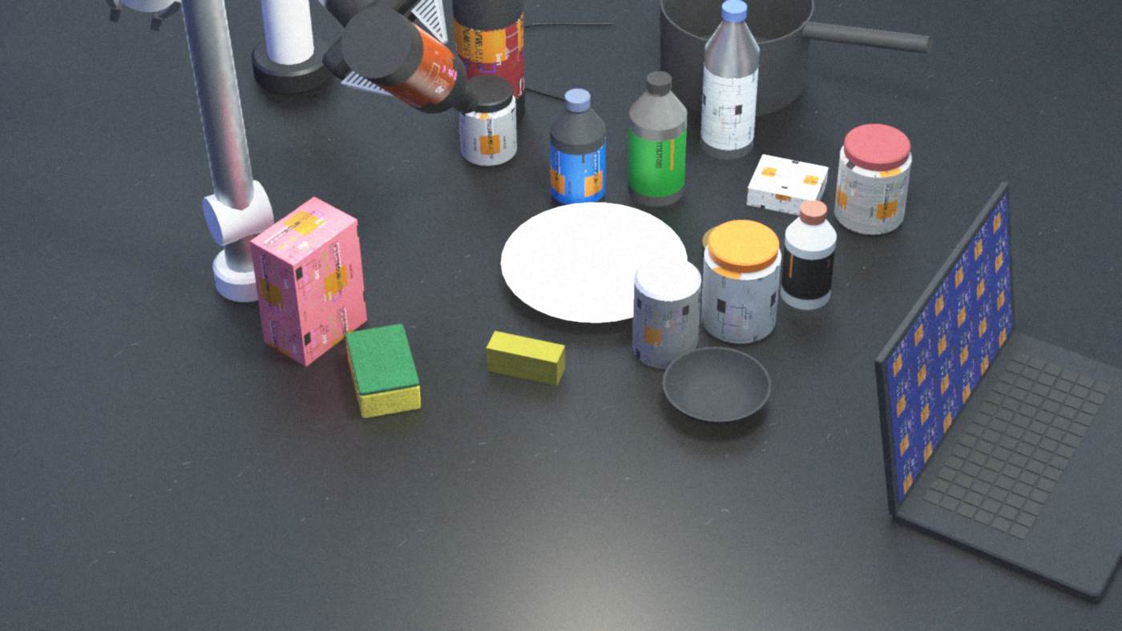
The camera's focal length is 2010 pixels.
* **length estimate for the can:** 0.13m
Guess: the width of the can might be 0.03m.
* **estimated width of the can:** 0.07m
